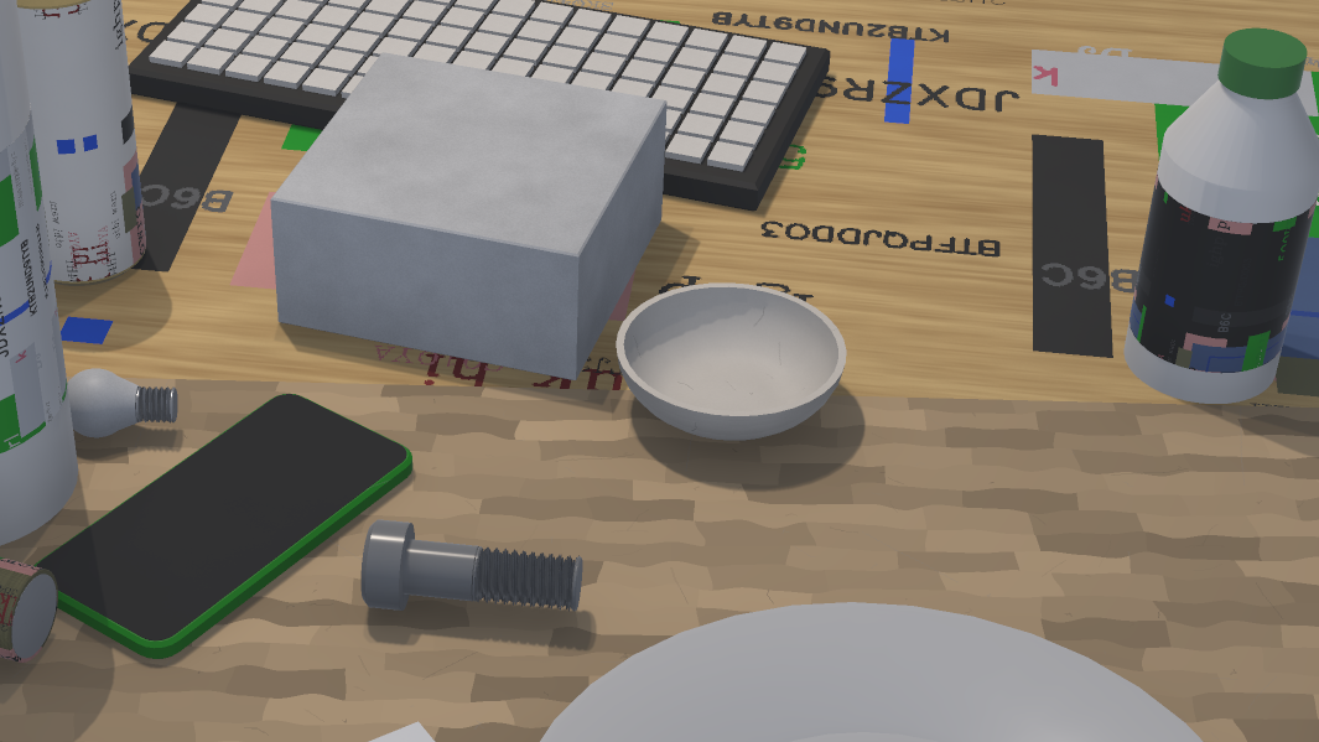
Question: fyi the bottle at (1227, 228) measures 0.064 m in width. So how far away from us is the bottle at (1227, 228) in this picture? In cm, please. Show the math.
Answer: Real span = 6.4 cm, as given
Opposite edges: (1152, 197), (1308, 233)
Span in the image = √((1308 − 1152)² + (233 − 197)²) = 160 px
Focal length ≈ 2570 px
Depth = focal length × real span / span in the image = 2570 × 6.4 / 160 = 102.8 cm
